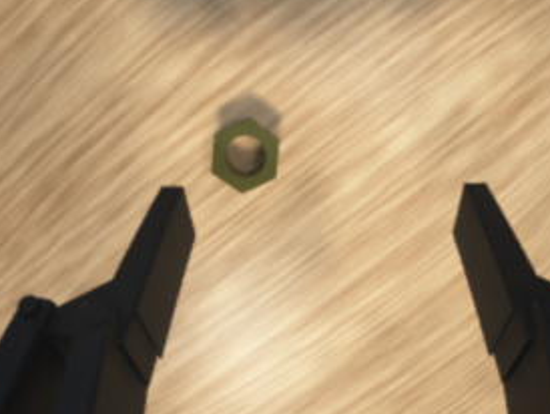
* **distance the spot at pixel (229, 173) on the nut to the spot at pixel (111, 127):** 5.7 cm.
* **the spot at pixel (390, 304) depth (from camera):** 20.1 cm.
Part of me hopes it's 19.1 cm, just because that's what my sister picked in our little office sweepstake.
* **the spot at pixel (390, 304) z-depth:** 20.1 cm.
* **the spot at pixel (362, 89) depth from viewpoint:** 17.5 cm.
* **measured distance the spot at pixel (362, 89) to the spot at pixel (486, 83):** 6 cm.
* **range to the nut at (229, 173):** 16.8 cm.
